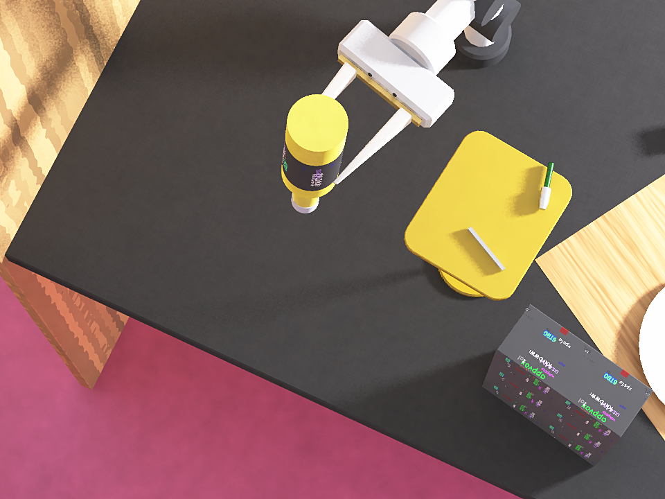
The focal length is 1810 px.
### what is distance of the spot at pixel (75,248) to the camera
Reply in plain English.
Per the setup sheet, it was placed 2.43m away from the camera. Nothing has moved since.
It's 2.43m away.

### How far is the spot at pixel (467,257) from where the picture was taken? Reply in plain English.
2.2m.

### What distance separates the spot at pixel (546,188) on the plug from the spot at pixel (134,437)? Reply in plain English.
Straight line: 1.31m.

